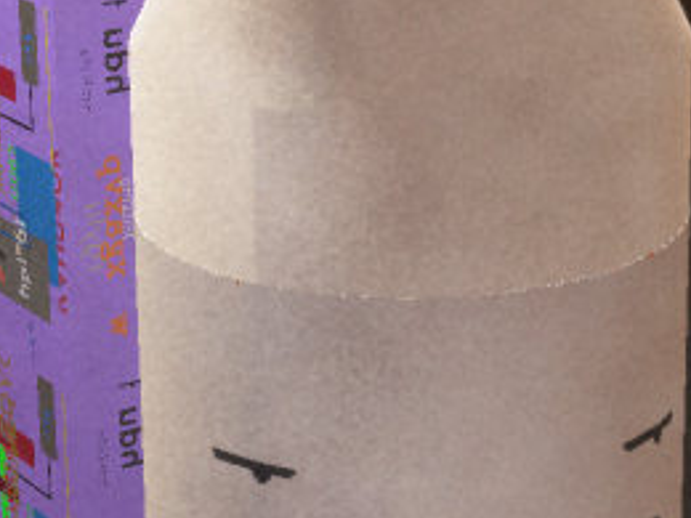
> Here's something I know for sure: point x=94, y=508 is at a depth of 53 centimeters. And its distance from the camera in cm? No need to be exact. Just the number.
53
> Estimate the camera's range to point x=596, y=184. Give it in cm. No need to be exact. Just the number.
38
